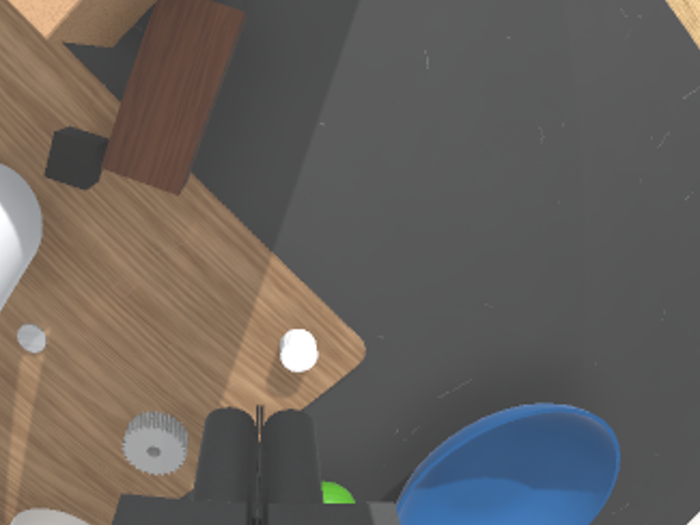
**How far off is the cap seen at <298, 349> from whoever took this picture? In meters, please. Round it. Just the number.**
0.28

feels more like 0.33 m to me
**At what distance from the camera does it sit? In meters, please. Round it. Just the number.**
0.28

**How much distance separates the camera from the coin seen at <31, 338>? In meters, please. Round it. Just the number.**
0.27

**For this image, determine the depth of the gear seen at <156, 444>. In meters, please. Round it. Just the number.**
0.29

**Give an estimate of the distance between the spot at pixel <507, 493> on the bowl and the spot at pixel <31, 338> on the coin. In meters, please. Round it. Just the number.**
0.33

